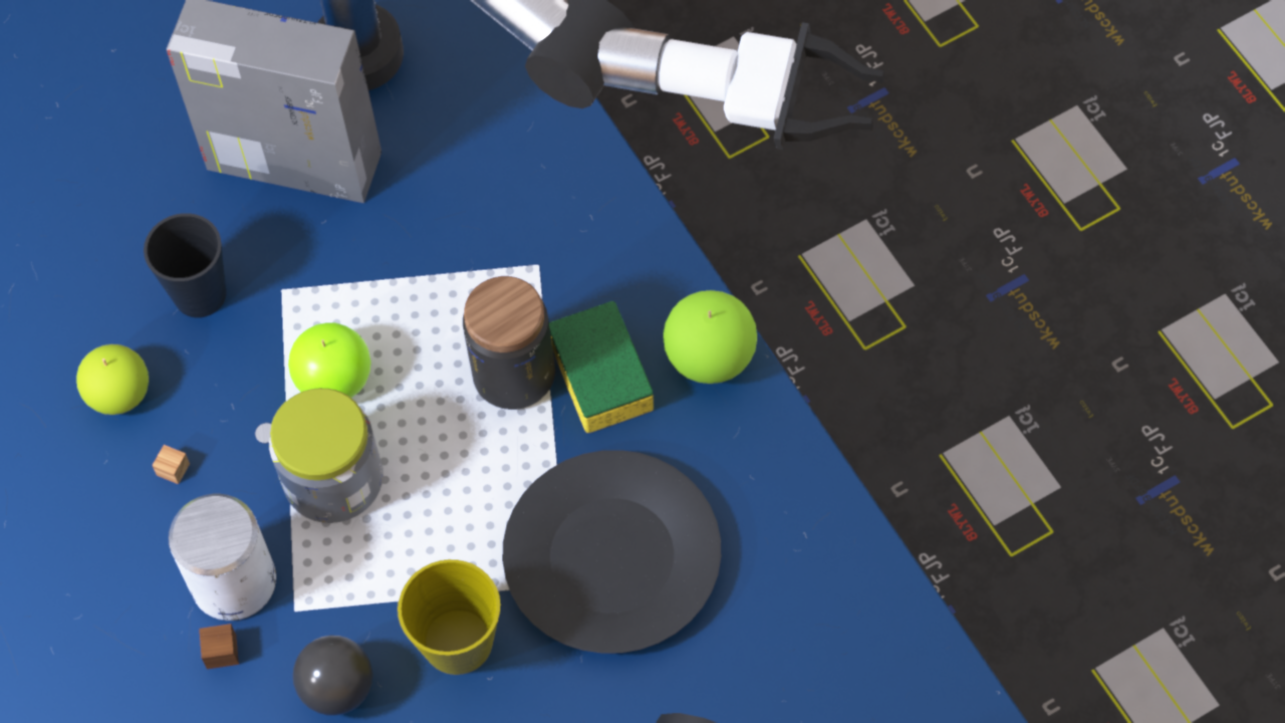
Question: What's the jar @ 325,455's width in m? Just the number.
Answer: 0.09

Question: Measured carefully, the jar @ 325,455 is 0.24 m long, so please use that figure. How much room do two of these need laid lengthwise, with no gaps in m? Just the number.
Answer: 0.48

